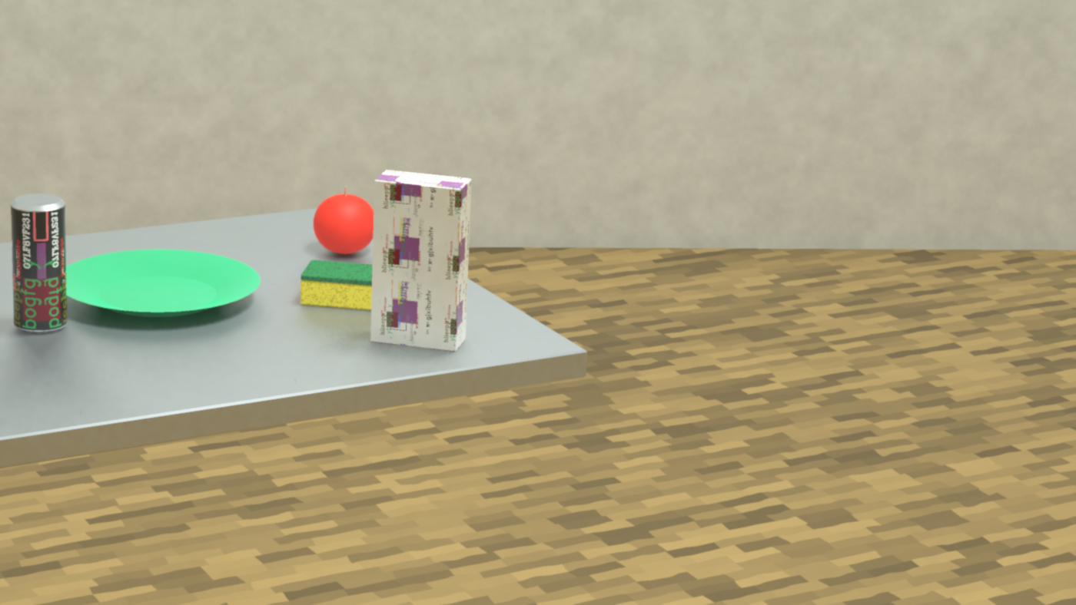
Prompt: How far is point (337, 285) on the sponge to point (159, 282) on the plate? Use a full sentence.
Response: Taking depth into account, point (337, 285) on the sponge and point (159, 282) on the plate are 20 cm apart.

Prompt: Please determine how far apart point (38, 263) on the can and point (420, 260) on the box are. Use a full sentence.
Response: The 3D distance between point (38, 263) on the can and point (420, 260) on the box comes to 38 cm.

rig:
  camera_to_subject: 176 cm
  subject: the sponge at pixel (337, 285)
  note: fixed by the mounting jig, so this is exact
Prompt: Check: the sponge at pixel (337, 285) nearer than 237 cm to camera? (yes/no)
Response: yes

